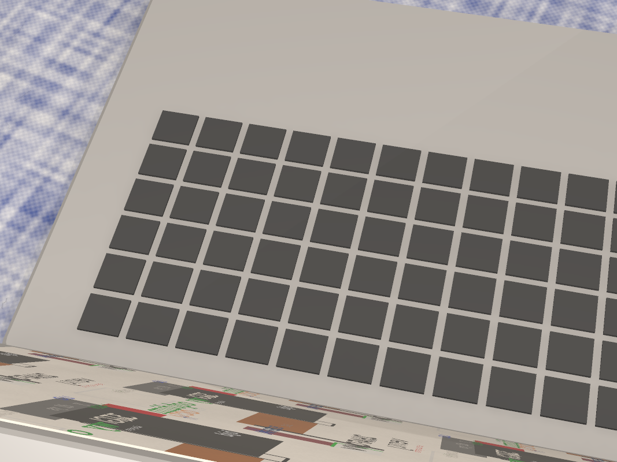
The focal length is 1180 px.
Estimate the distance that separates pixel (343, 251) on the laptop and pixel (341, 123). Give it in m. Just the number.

0.066

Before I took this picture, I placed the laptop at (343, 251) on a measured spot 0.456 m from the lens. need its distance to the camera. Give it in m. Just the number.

0.456

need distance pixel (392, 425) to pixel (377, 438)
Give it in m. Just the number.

0.047

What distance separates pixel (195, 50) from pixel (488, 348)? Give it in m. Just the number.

0.193

